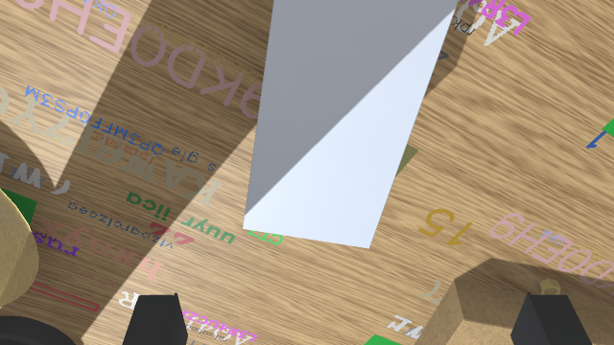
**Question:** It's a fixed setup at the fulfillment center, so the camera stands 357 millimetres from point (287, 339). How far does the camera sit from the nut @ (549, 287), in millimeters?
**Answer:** 304

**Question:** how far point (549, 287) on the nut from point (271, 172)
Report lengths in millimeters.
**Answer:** 212

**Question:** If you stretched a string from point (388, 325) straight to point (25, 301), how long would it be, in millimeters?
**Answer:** 250

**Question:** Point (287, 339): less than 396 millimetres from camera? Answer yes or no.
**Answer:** Yes.

